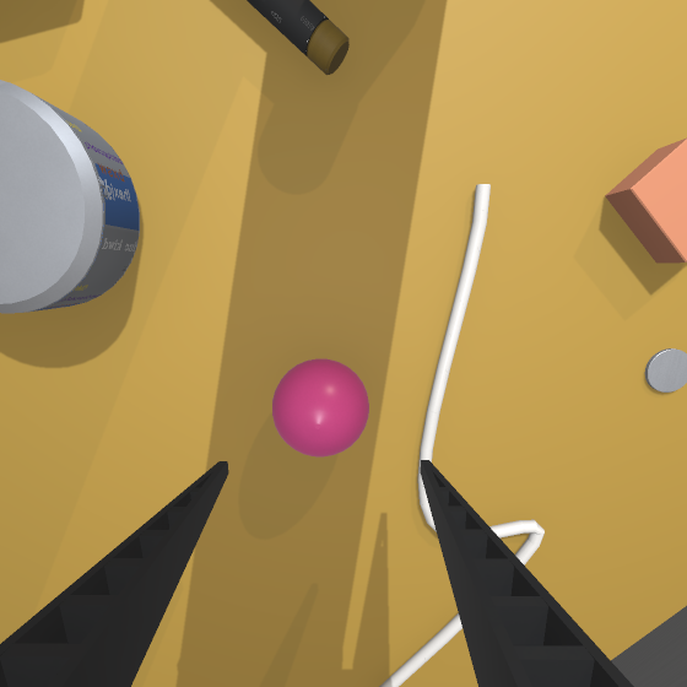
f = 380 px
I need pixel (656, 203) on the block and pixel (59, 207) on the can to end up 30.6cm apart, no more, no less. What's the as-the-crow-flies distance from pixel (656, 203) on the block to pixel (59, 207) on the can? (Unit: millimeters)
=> About 234 mm
